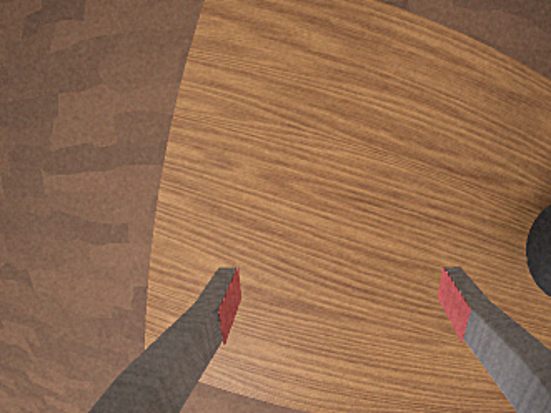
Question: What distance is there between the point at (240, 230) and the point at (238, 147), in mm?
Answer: 45 mm

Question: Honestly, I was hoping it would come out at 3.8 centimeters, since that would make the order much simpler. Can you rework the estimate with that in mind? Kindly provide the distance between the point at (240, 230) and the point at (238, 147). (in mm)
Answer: 45 mm

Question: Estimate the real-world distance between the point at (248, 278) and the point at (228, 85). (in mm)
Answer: 106 mm

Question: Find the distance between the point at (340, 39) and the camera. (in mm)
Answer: 155 mm

